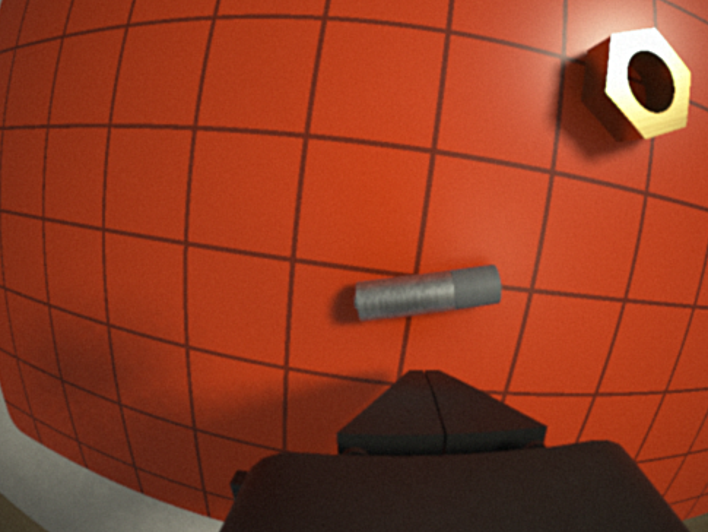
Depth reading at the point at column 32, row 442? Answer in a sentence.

It's 198 millimeters away.

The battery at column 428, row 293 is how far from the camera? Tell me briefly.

About 128 millimeters from the camera.

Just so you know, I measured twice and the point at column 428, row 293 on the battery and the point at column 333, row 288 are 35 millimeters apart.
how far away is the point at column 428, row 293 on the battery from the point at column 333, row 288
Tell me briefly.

35 millimeters, as you mentioned.

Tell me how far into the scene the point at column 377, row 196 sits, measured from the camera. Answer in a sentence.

That's 130 millimeters.

